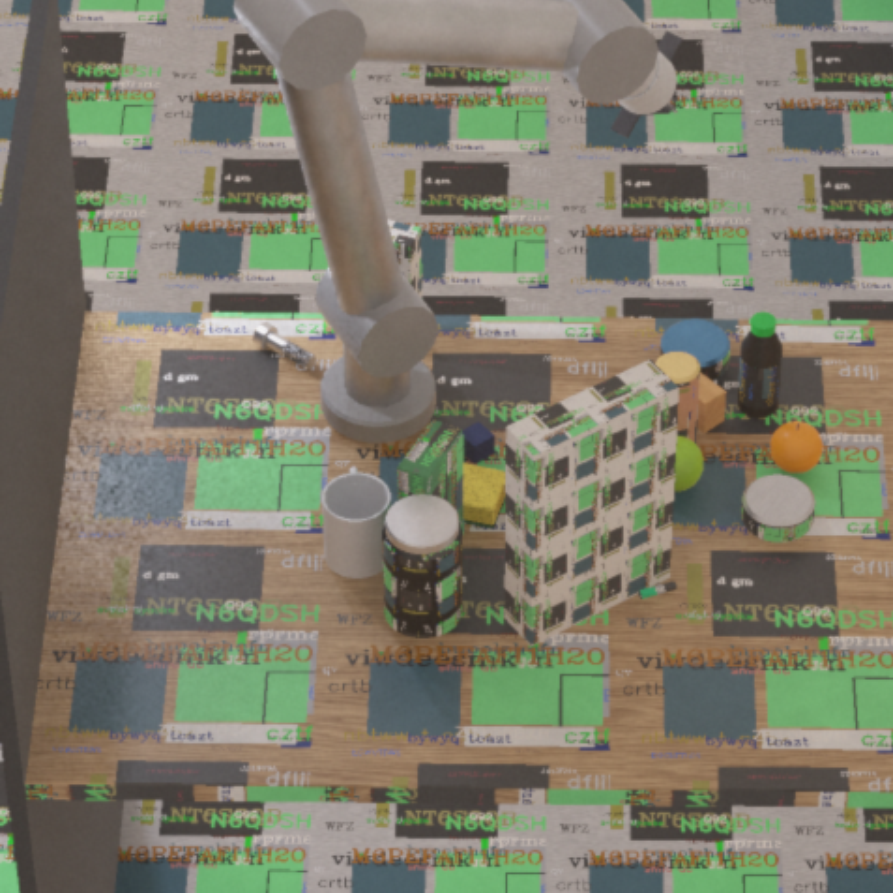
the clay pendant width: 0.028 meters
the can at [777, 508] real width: 0.08 meters
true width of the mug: 0.07 meters
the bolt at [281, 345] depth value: 4.87 meters
